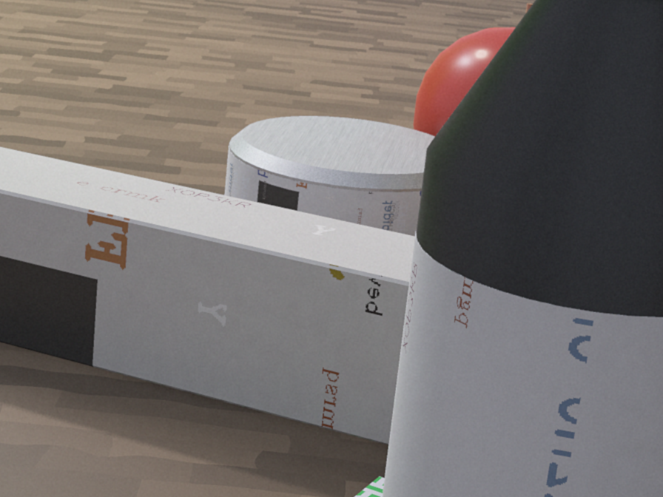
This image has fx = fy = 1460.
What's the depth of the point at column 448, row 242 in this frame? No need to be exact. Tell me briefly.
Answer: The camera is 23 cm from the point at column 448, row 242.
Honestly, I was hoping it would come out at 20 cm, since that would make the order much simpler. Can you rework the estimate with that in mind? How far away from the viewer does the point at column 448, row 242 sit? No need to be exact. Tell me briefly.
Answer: Depth: 23 cm.
